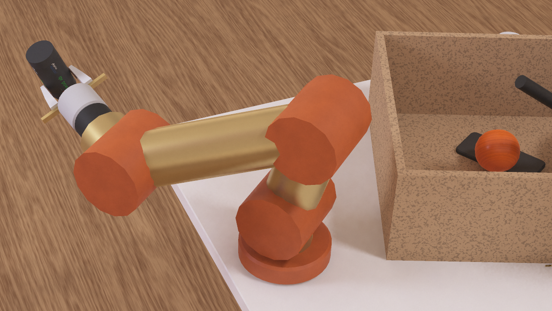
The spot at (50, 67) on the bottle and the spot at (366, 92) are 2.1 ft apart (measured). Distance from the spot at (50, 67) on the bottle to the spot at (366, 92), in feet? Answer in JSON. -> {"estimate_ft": 2.1}
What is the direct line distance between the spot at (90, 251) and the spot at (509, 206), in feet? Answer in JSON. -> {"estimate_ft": 4.2}
